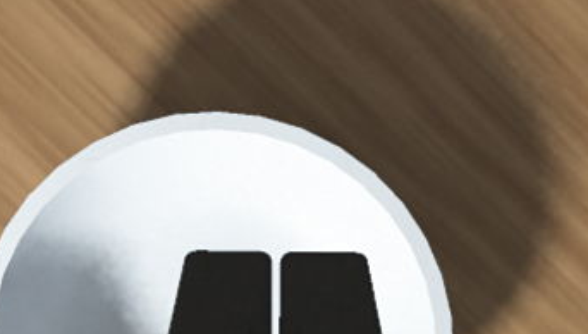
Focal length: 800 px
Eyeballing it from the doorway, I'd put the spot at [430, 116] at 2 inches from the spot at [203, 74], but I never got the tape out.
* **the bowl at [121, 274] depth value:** 6.1 inches.
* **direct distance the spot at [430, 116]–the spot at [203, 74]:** 1.8 inches.
